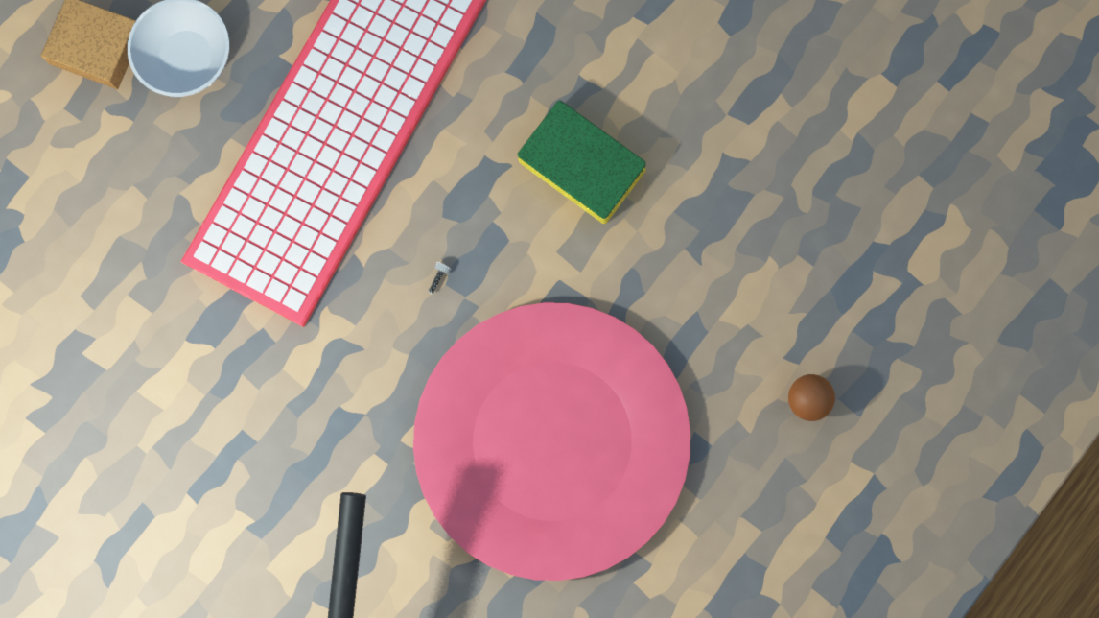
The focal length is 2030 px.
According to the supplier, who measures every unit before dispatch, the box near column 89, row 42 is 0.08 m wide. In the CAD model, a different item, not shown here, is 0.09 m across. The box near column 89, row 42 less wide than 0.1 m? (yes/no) Yes
